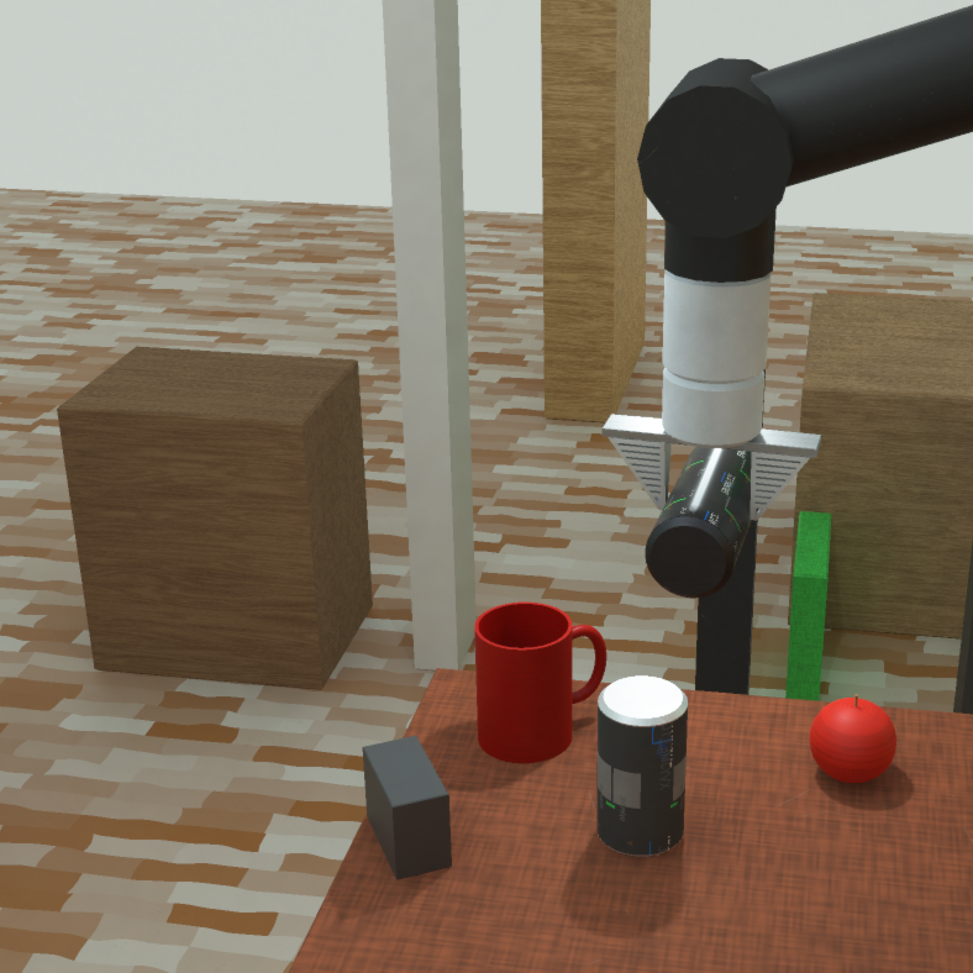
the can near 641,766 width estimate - 6.3 centimeters
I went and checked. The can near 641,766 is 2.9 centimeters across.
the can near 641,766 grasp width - 2.9 centimeters
